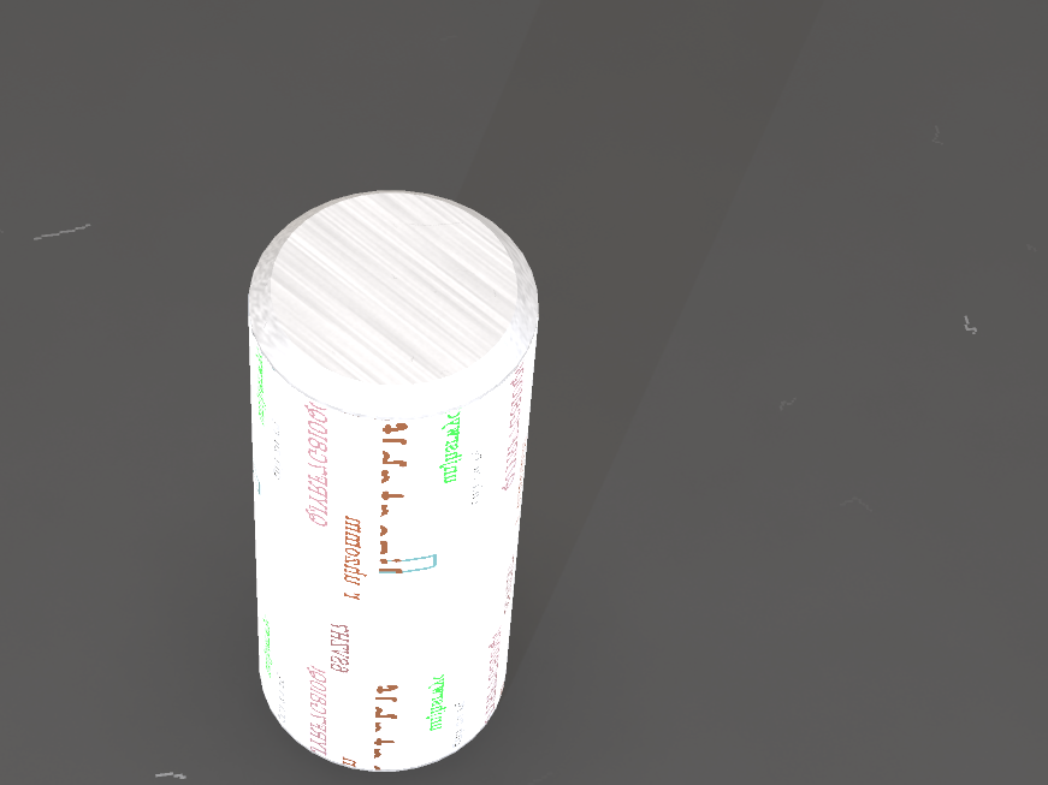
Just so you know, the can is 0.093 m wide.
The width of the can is 0.093 m.
